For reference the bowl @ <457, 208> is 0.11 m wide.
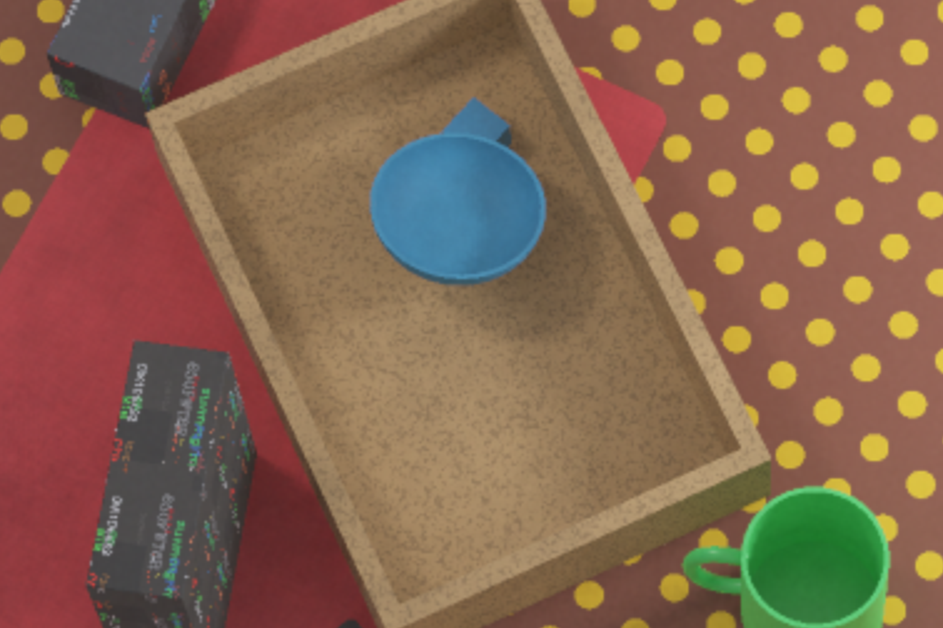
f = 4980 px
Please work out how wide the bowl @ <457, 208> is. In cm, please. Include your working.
Physical span = 11.0 cm (your figure)
No estimate is needed, so the answer is 11.0 cm.
